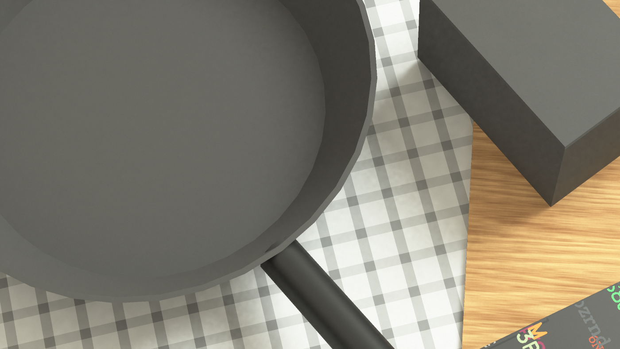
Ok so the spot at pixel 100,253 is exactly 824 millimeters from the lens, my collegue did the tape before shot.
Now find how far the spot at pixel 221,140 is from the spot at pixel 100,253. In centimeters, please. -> 8.5
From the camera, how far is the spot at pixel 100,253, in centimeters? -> 82.4
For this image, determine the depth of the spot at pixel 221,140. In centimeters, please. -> 84.5
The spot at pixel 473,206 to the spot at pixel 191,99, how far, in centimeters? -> 15.6
